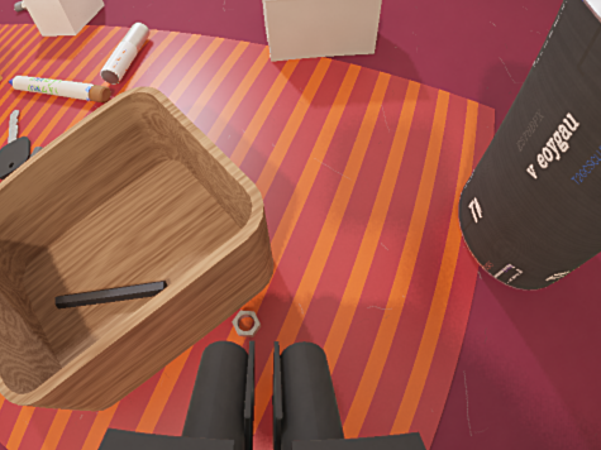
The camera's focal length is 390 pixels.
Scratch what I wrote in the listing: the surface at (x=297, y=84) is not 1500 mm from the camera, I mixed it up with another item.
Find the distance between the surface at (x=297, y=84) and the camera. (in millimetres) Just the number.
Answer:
211
